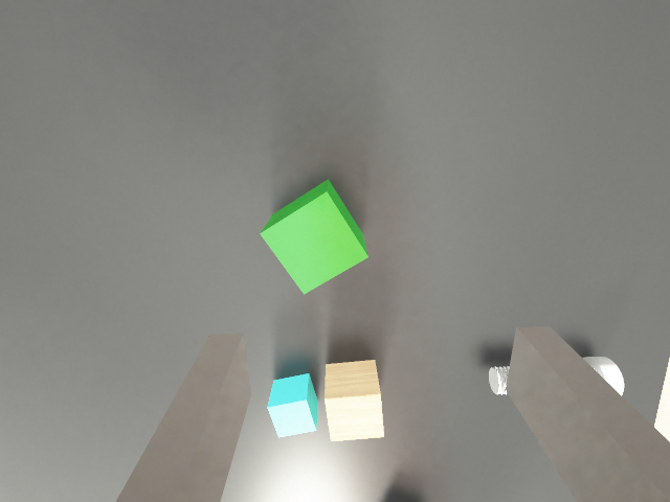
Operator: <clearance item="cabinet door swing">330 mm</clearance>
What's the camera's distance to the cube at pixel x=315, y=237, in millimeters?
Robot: 203 mm.
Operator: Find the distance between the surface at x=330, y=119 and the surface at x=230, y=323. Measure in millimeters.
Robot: 161 mm.
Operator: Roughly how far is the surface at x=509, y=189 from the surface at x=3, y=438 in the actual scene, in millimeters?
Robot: 447 mm.
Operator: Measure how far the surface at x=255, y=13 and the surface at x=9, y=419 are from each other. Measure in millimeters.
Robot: 367 mm.
